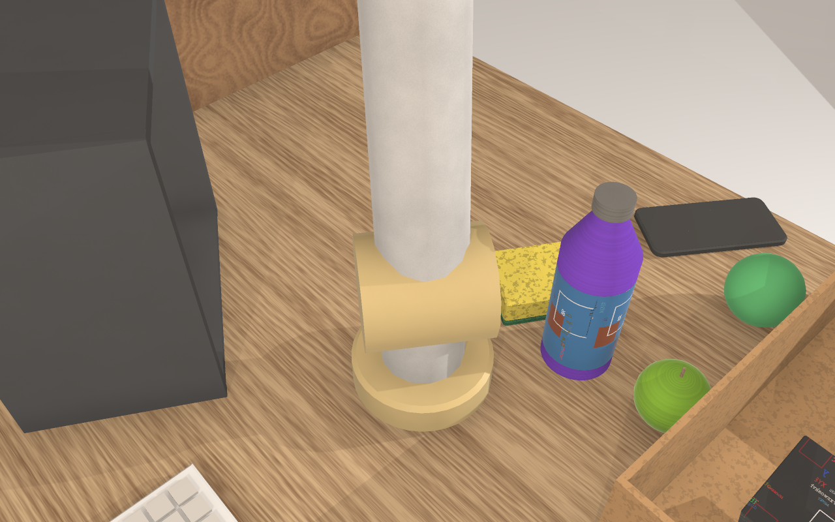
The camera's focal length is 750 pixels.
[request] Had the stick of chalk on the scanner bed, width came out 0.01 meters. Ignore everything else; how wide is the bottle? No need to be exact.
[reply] Around 0.06 meters, I'd say.
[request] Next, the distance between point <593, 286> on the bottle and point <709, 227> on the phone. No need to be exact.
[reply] Around 0.27 meters, point to point.
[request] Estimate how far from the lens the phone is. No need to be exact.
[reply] The phone sits about 0.76 meters away.
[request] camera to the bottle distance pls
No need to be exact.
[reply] 0.56 meters, roughly.
